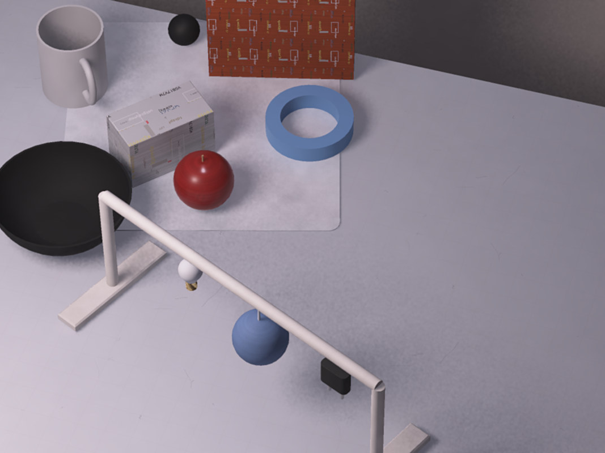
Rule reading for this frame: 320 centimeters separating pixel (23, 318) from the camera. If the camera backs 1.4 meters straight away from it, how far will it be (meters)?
4.6 meters.
